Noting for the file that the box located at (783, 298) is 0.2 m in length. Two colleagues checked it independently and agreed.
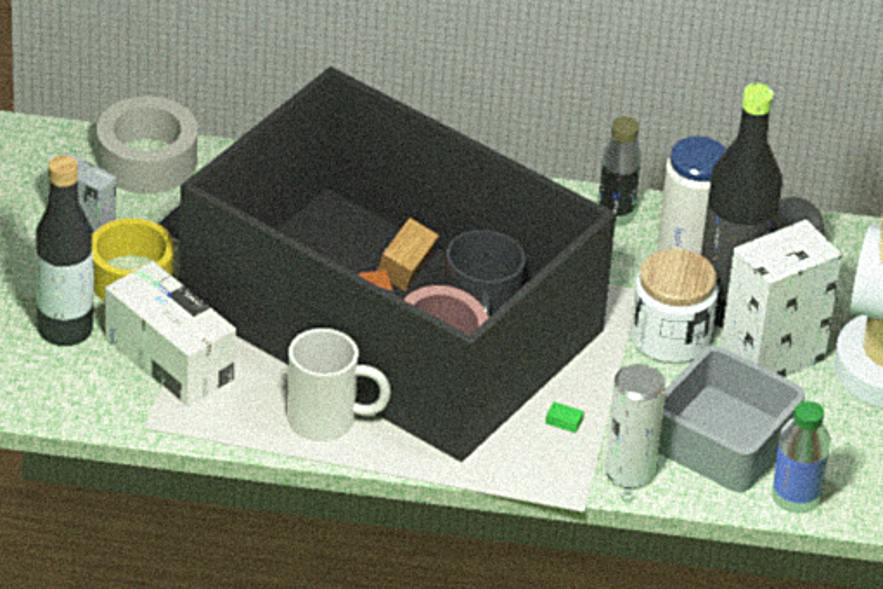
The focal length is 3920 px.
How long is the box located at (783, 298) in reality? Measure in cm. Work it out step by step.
True size ≈ 20.0 cm (given)
Answer: 20.0 cm
